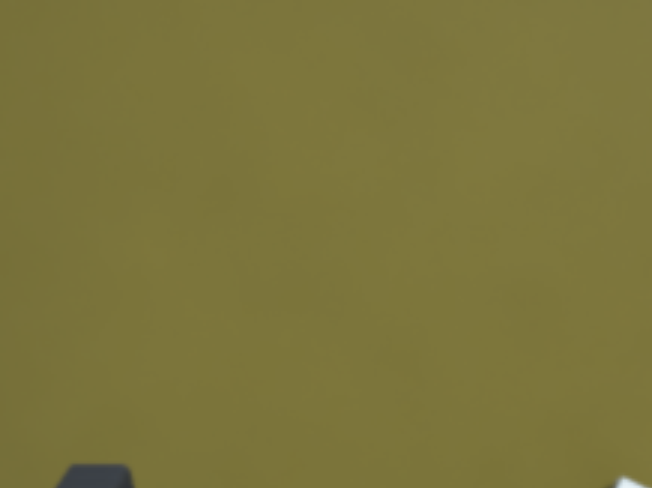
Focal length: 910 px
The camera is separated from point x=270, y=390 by 14.2 centimeters.
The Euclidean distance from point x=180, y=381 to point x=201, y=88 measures 4.6 centimeters.
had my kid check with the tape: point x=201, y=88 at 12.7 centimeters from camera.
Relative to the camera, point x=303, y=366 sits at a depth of 13.1 centimeters.
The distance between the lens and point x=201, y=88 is 12.7 centimeters.
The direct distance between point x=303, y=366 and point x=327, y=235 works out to 2 centimeters.
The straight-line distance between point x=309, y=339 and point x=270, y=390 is 1.1 centimeters.
